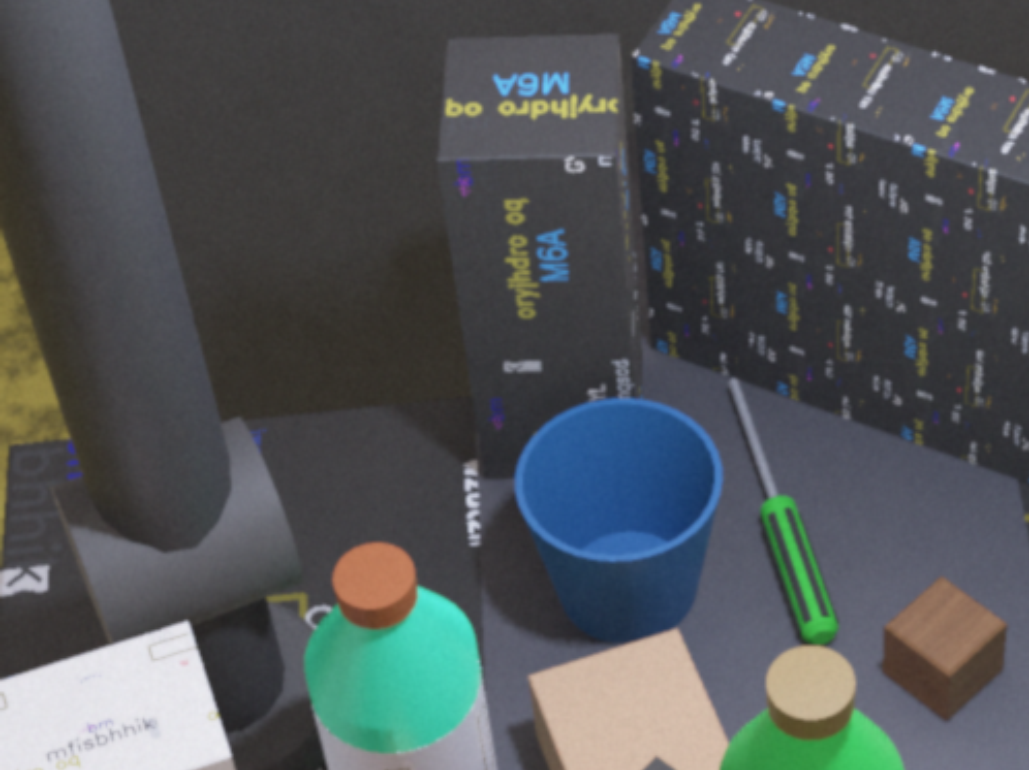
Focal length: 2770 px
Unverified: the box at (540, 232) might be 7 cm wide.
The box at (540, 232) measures 8 cm across.
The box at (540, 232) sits 114 cm from the camera.
